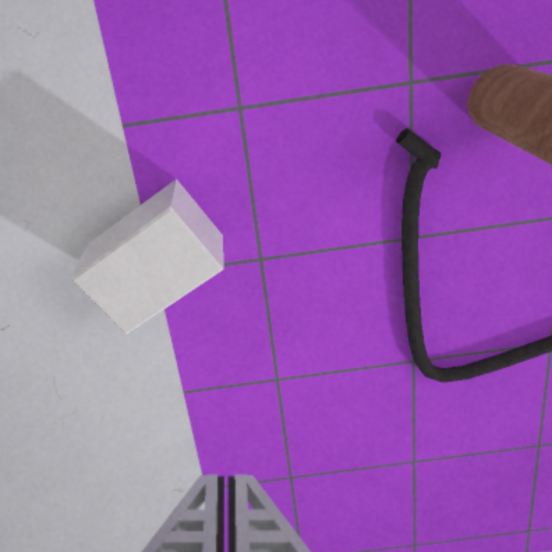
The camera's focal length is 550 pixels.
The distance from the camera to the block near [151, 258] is 167 millimetres.
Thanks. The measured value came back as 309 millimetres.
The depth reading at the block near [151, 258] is 309 millimetres.
